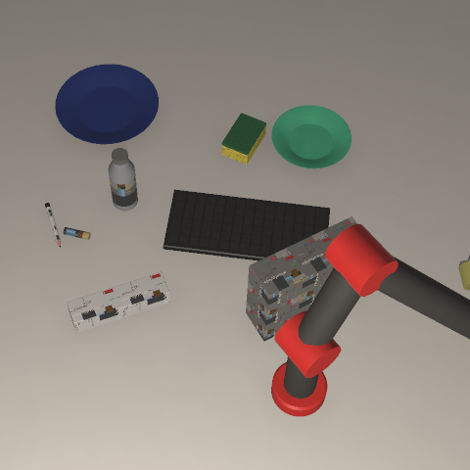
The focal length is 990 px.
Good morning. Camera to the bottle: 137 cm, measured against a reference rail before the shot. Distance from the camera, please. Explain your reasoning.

Depth = 137.0 cm, as given
So the depth is 137.0 cm.
